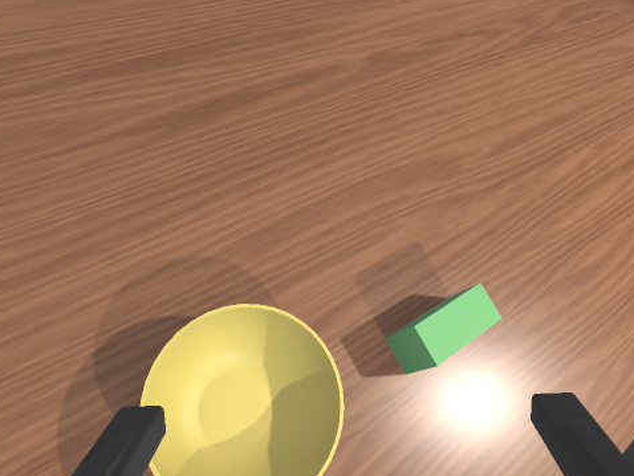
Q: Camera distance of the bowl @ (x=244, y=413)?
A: Roughly 0.436 metres from the viewpoint.
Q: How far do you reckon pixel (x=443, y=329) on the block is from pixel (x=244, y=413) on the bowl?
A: I'd say 0.183 metres.
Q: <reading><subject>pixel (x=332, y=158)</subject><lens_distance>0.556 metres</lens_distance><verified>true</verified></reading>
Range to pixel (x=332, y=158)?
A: Based on your figure, 0.556 metres.
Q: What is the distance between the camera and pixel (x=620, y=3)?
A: It's 0.882 metres away.
